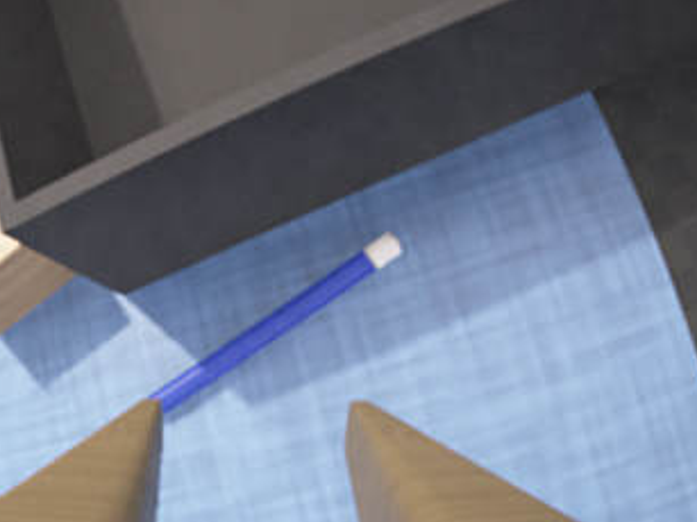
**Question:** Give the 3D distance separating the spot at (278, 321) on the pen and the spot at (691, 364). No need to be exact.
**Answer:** approx 13cm

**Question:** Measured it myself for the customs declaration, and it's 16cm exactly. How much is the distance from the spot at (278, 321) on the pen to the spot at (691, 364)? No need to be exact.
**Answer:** It comes to 16cm.

